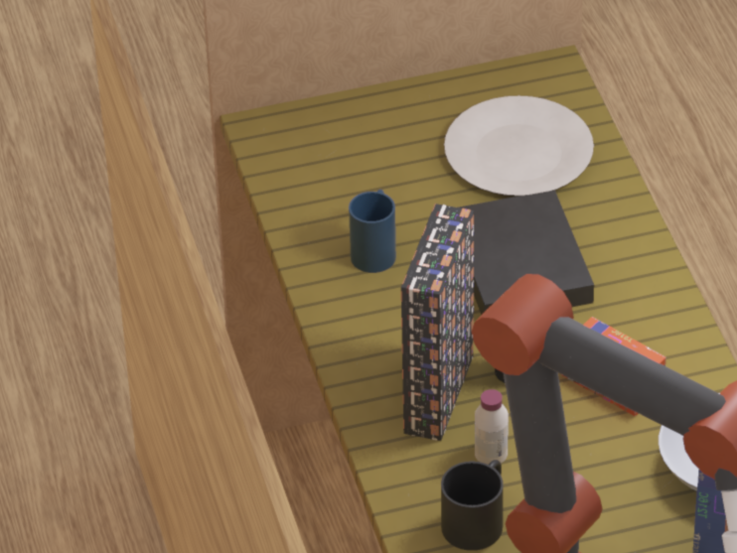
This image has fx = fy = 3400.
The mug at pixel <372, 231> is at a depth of 5.01 metres.
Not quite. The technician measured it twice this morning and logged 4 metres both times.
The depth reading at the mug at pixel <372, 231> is 4 metres.
